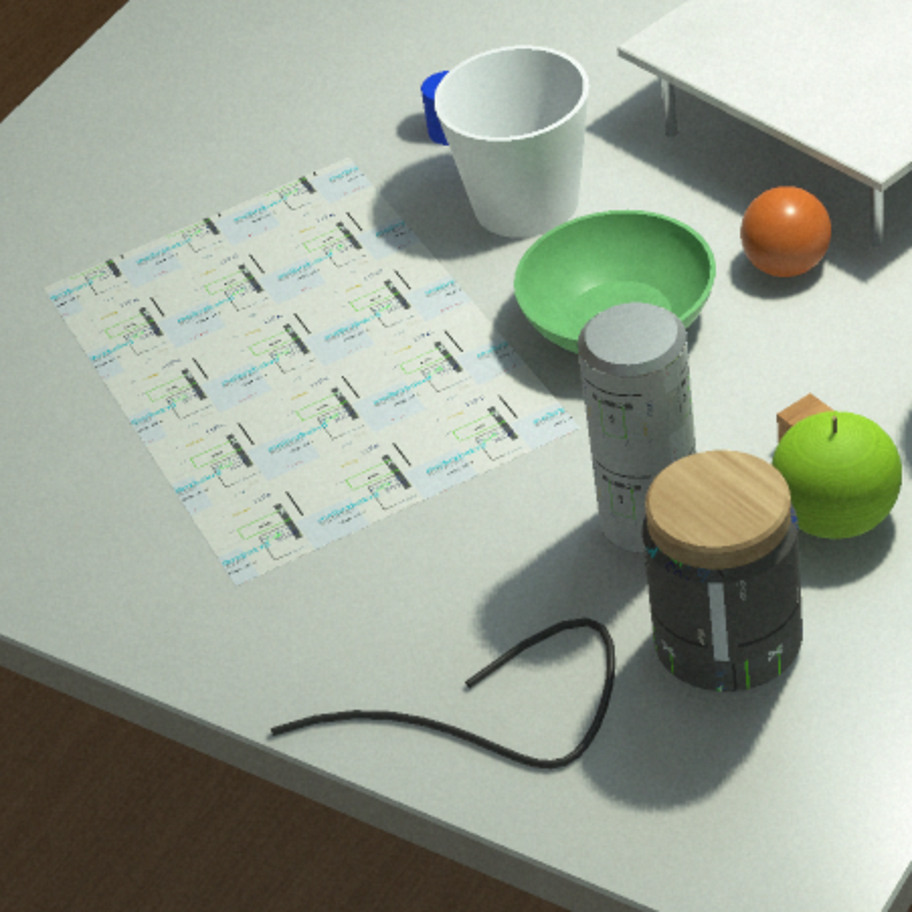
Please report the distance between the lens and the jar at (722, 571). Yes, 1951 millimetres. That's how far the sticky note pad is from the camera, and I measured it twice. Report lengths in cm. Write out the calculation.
Physical span ≈ 7.1 cm
Edges: (648, 574), (799, 567)
Apparent span = sqrt((799 - 648)^2 + (574 - 567)^2) = 151 px
Focal length ≈ 2550 px
Distance = focal length * physical span / apparent span = 2550 * 7.1 / 151 = 119.9 cm
